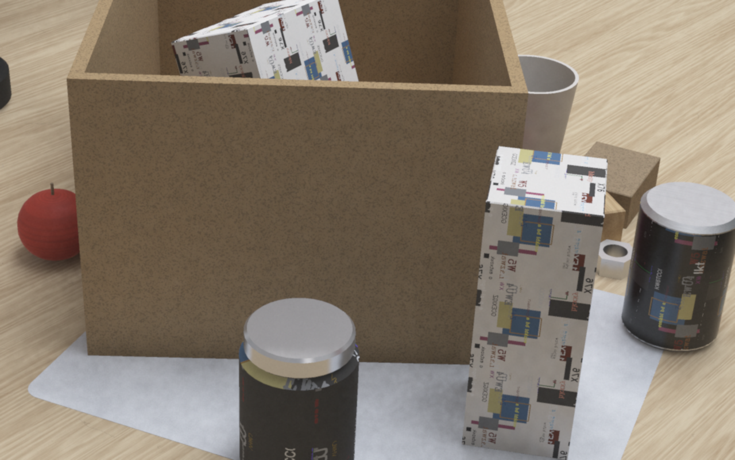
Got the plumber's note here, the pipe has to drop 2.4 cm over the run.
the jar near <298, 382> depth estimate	82.5 cm
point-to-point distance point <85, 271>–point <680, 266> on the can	42.5 cm
